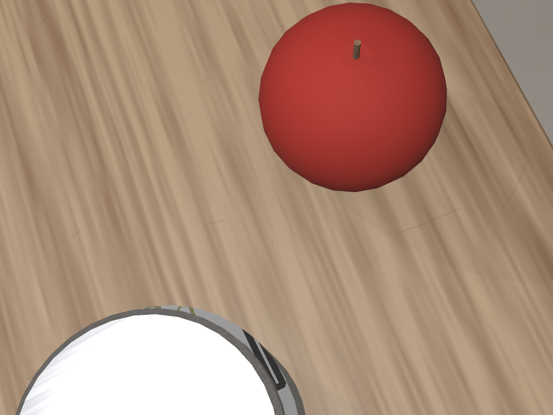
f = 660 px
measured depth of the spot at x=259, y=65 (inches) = 13.1
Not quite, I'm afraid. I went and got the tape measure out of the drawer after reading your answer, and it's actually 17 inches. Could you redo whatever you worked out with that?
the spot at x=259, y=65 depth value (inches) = 17
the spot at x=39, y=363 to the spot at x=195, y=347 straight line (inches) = 7.6
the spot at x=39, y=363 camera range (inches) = 15.2
